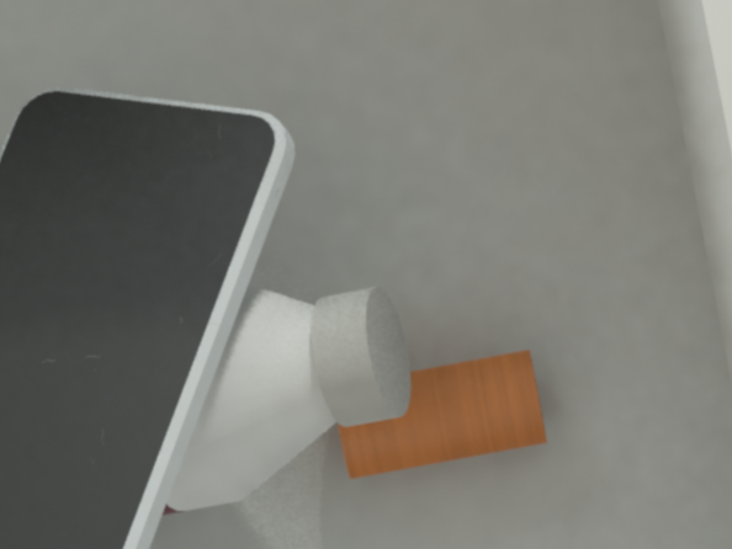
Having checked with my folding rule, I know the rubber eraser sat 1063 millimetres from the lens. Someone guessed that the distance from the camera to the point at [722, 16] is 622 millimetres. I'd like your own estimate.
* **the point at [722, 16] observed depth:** 783 millimetres
